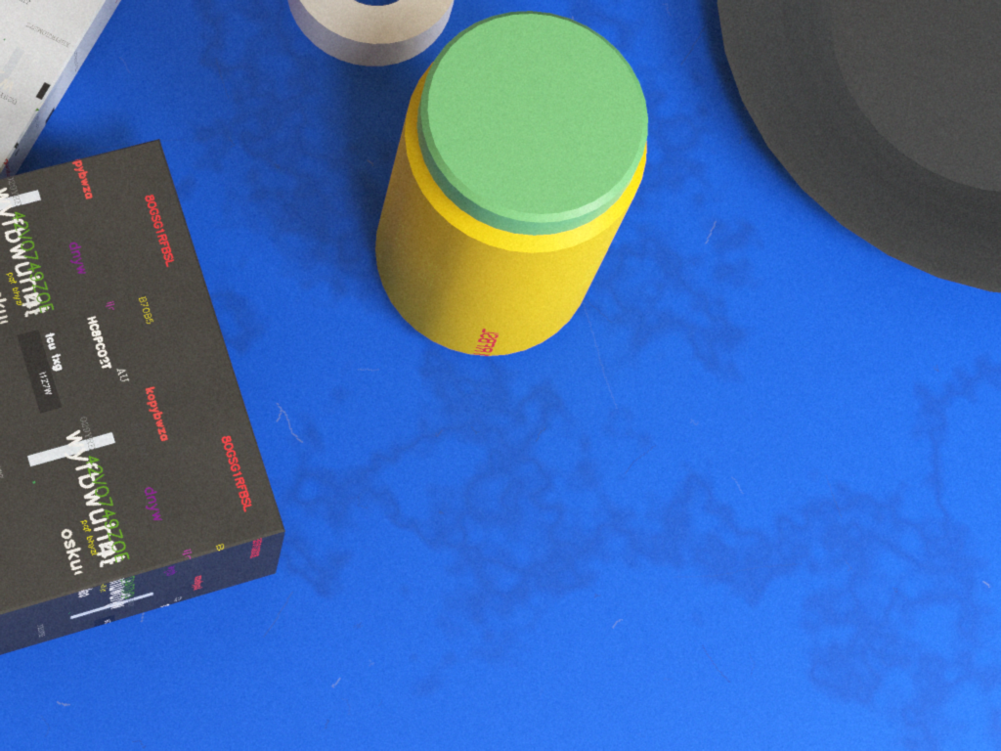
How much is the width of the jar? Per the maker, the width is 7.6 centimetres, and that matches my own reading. 7.6 centimetres wide.
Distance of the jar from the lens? 78.5 centimetres.
